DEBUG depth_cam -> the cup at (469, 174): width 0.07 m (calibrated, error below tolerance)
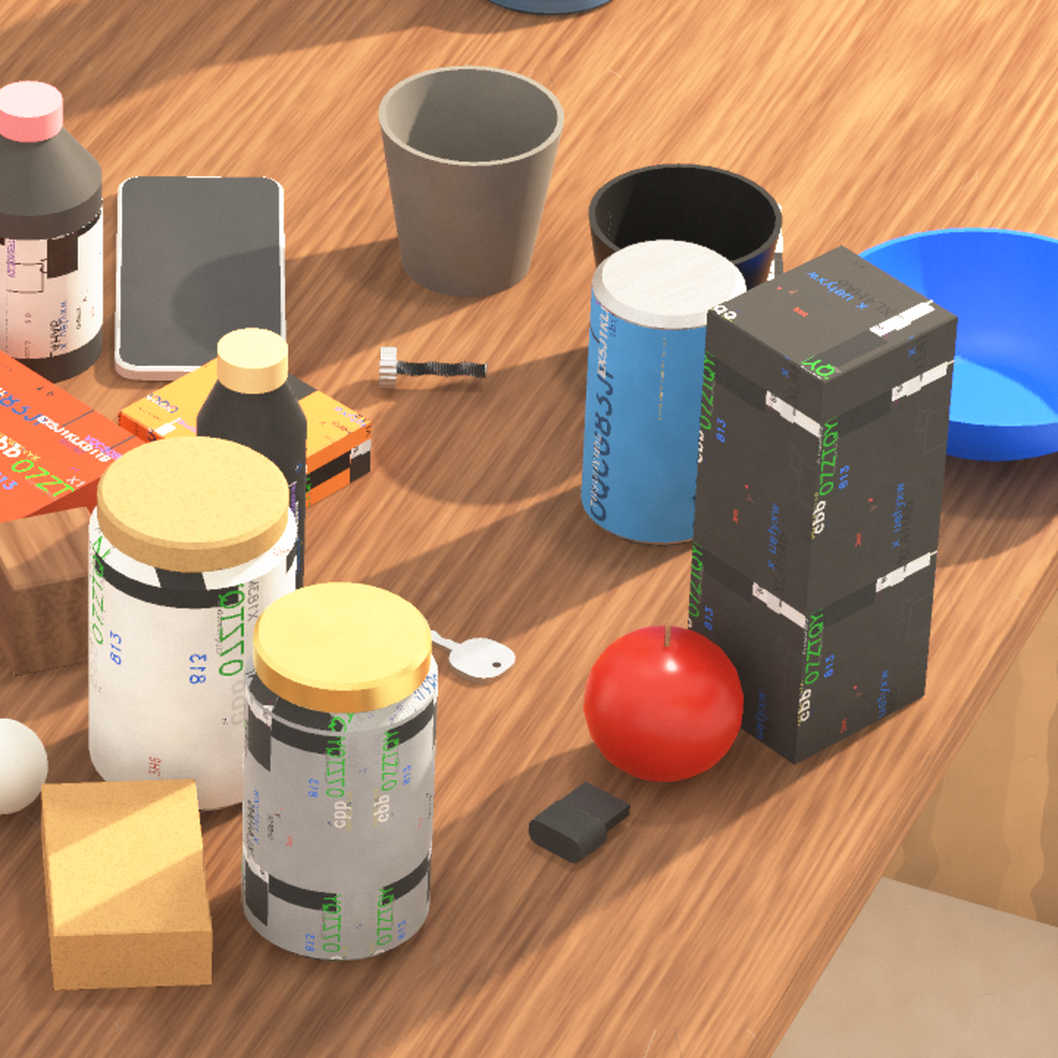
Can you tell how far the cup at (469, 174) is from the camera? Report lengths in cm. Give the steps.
Actual span: about 7.0 cm (given)
Edges: (390, 181), (548, 181)
Span in the image = 548 - 390 = 158 px
Focal length: about 6840 px
Distance from the camera = focal length * actual span / span in the image = 6840 * 7.0 / 158 = 303.0 cm
